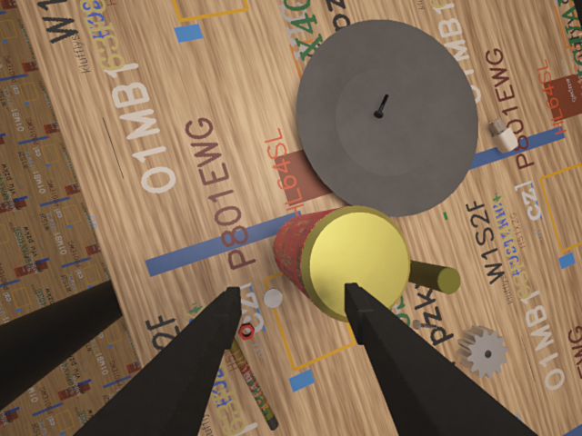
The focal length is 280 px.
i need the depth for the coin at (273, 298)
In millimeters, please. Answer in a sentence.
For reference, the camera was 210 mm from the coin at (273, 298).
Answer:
Relative to the camera, the coin at (273, 298) sits at a depth of 210 mm.
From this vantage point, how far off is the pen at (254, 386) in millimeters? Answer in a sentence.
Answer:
The pen at (254, 386) sits 200 mm from the camera.
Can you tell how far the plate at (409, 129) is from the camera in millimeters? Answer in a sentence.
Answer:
The scene depth at the plate at (409, 129) is 235 mm.
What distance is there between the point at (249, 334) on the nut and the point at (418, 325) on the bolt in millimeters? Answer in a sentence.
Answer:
A string stretched from the point at (249, 334) on the nut to the point at (418, 325) on the bolt would measure 136 mm.
